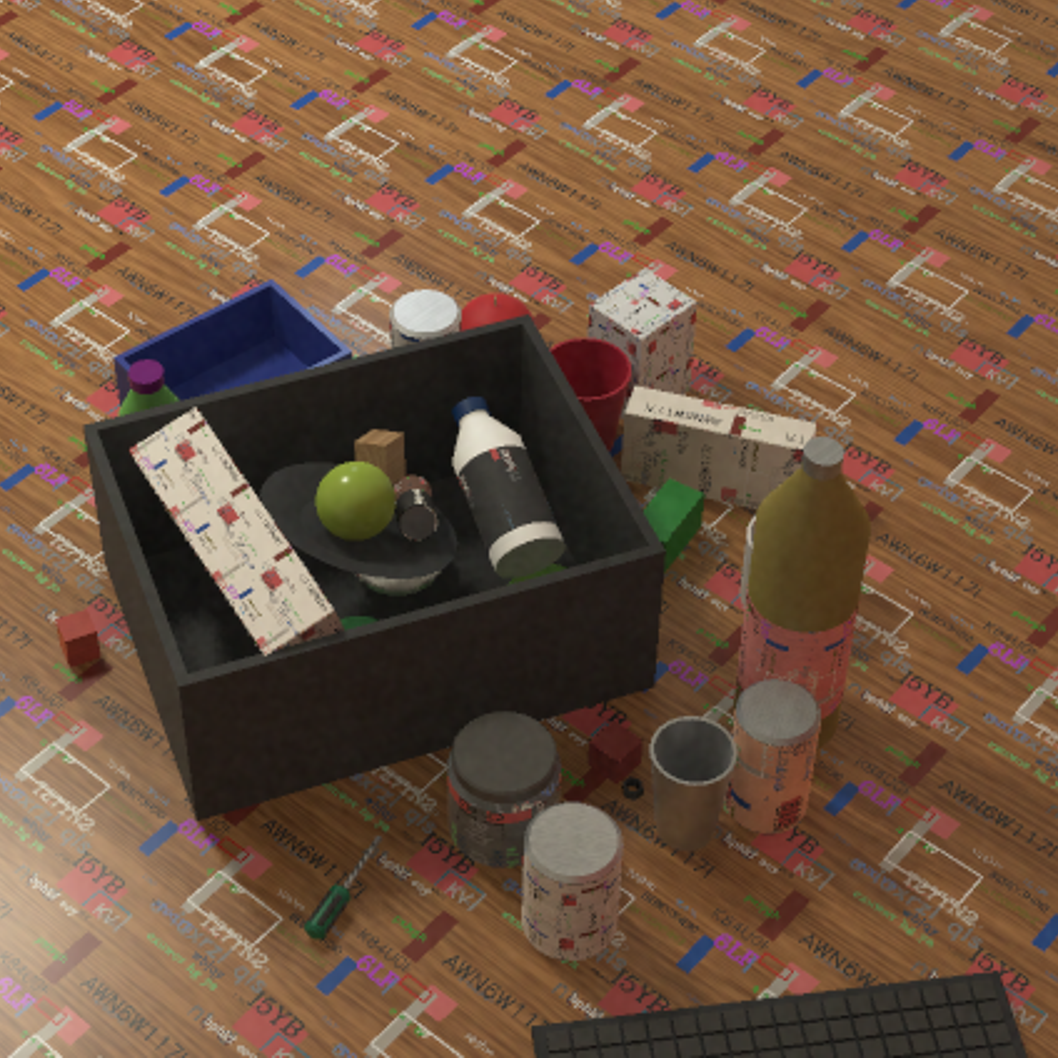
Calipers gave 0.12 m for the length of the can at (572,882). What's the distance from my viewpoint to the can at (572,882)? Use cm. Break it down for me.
Real span = 12.0 cm (as stated)
Edges: (567, 959), (575, 805)
Span in the image = √((575 − 567)² + (959 − 805)²) = 154 px
Focal length ≈ 2420 px
Depth = focal length × real span / span in the image = 2420 × 12.0 / 154 = 188.6 cm
